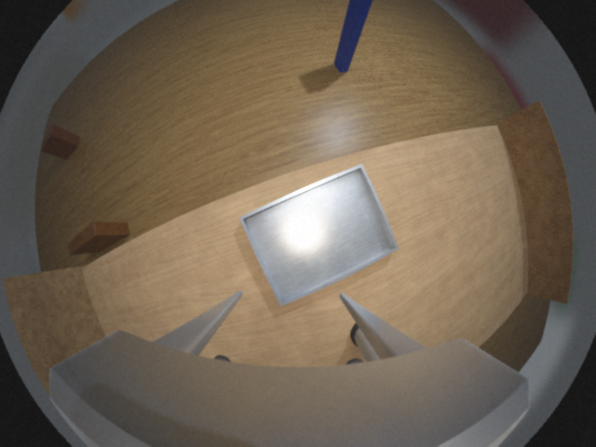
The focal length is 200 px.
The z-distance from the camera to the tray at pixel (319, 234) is 18.2 in.
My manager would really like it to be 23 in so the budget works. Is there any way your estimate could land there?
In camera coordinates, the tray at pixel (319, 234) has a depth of 18.2 in.
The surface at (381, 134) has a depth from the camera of 51.1 in.
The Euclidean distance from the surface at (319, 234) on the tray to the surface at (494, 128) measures 37.7 in.
